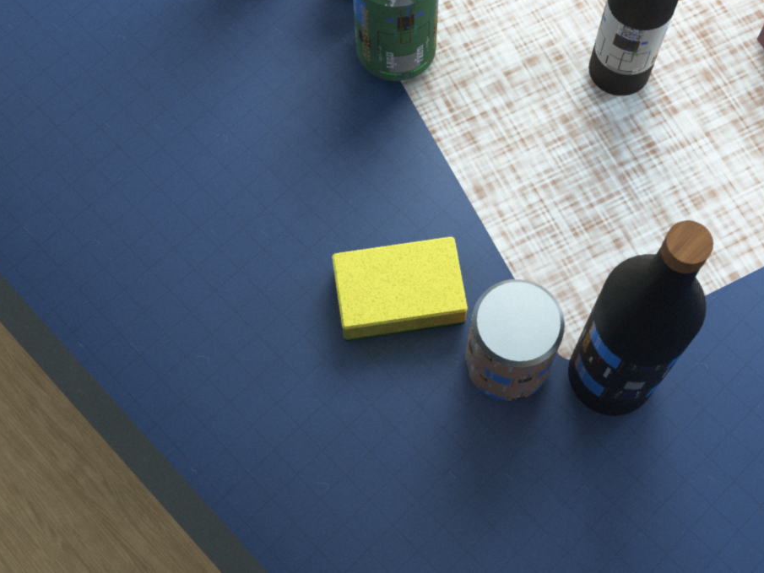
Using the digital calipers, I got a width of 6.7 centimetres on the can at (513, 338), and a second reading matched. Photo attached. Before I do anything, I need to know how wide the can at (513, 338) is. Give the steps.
Real size = 6.7 cm (given)
So the width is 6.7 cm.
